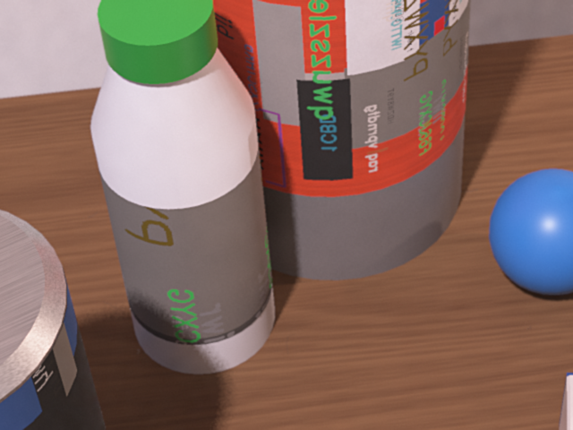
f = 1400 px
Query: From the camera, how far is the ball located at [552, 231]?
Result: 42.4 centimetres
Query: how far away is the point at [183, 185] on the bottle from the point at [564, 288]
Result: 13.2 centimetres
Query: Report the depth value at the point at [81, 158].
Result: 50.7 centimetres
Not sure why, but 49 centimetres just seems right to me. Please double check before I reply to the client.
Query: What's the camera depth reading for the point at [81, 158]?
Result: 50.7 centimetres
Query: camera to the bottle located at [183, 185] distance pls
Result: 37.7 centimetres
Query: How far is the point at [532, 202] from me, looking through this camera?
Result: 42.8 centimetres
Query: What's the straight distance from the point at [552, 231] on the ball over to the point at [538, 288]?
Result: 2.2 centimetres
